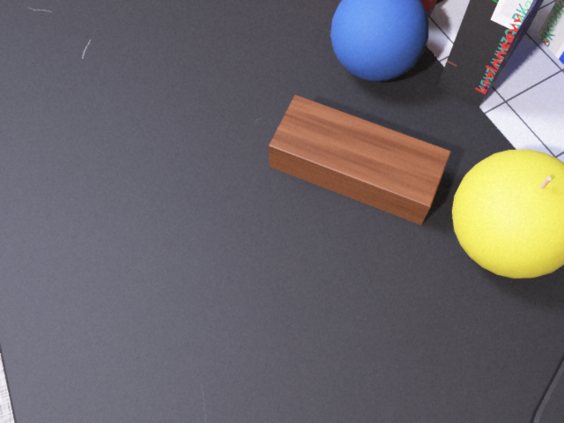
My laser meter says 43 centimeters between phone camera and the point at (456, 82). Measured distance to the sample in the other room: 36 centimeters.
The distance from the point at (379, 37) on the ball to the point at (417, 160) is 8.3 centimeters.
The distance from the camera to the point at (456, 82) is 43 centimeters.
